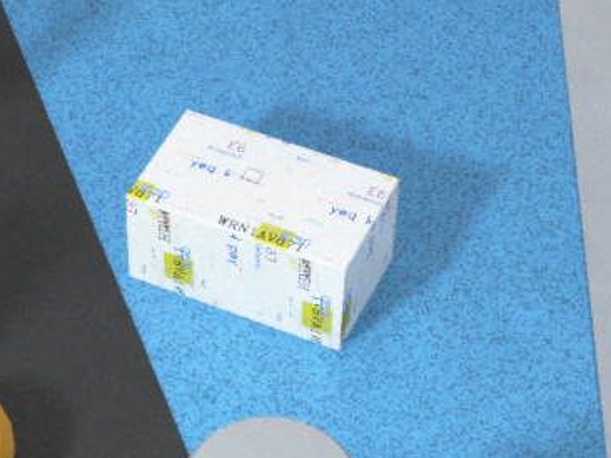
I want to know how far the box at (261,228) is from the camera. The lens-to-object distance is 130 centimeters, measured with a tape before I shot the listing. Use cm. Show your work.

Distance: about 130.0 cm (from the question)
There's nothing to calculate: the depth is 130.0 cm.
